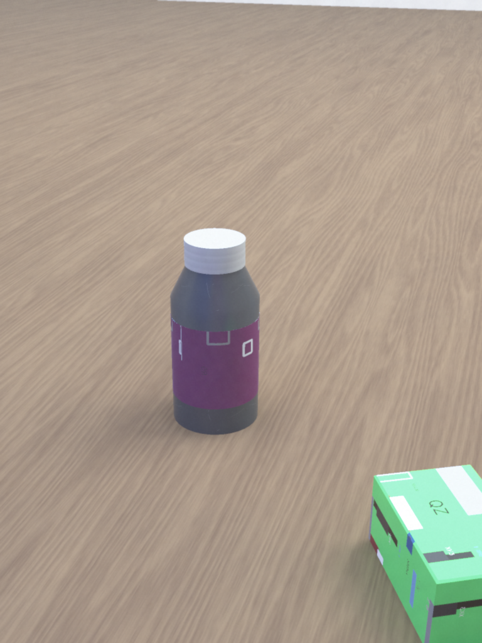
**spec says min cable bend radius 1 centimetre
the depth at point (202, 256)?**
Looks like 40.7 centimetres.

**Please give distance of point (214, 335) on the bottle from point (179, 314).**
Roughly 2.1 centimetres in a straight line.

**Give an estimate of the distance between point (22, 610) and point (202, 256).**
17.5 centimetres or so.

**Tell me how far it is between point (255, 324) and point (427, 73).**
Around 124 centimetres.

